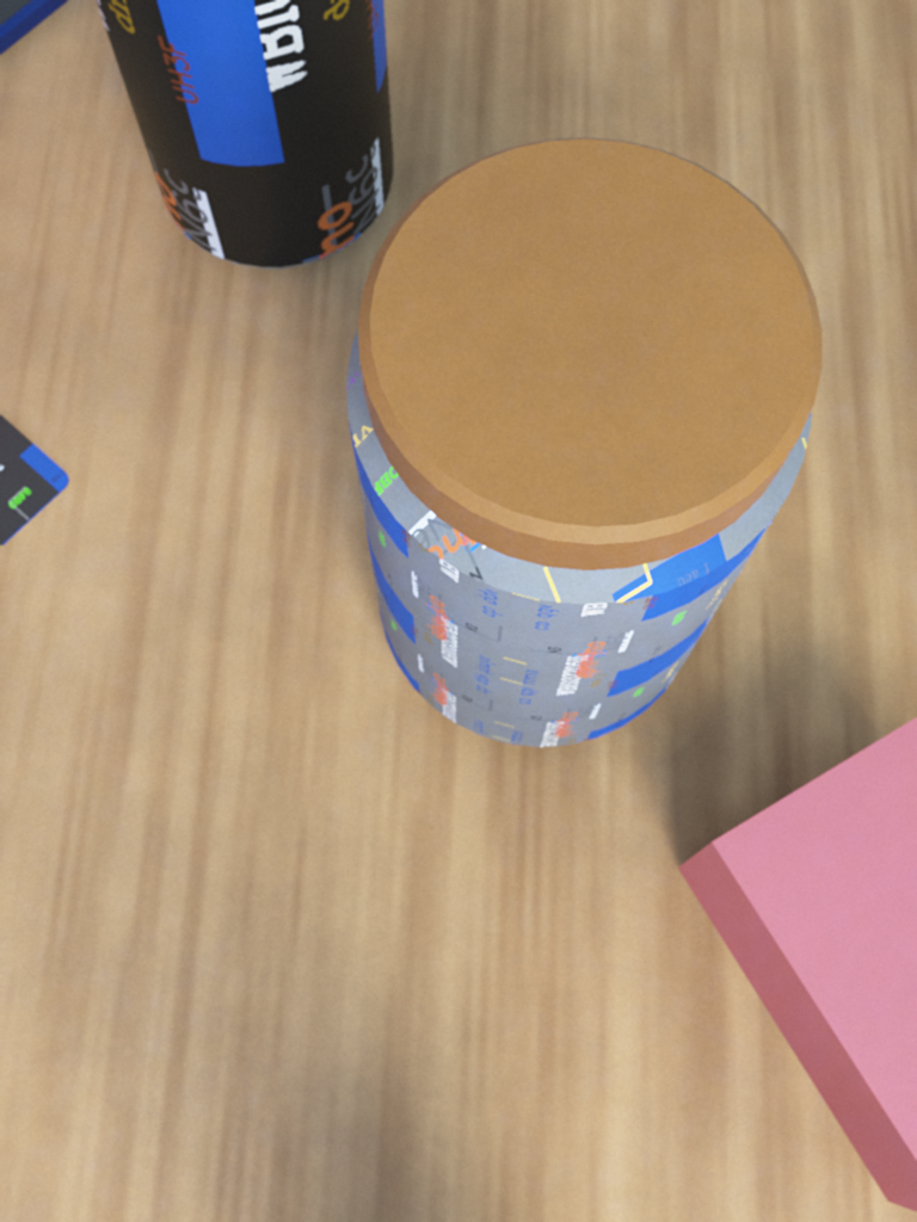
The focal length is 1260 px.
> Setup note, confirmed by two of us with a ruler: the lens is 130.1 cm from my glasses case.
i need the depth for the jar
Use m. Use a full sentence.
The depth of the jar is 0.192 m.
